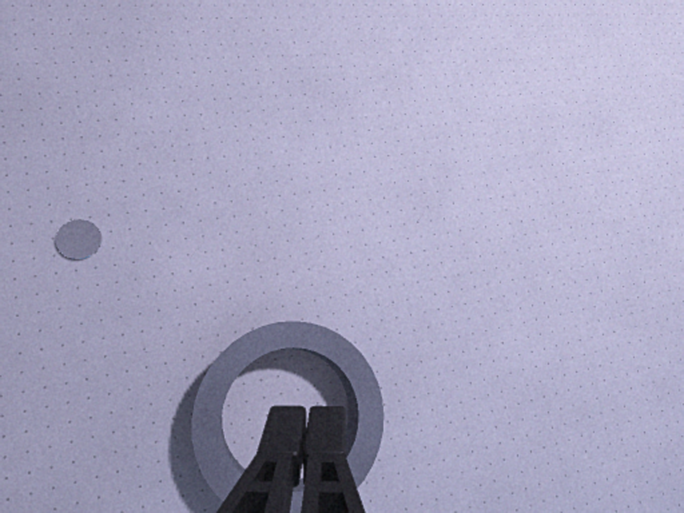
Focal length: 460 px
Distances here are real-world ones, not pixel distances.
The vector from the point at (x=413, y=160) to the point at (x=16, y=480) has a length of 0.304 m.
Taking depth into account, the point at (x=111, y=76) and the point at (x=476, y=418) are 0.326 m apart.
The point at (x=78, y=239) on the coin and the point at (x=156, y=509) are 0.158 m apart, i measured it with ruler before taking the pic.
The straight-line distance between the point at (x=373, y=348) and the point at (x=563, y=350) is 0.142 m.
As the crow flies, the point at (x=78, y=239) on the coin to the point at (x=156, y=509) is 0.158 m.
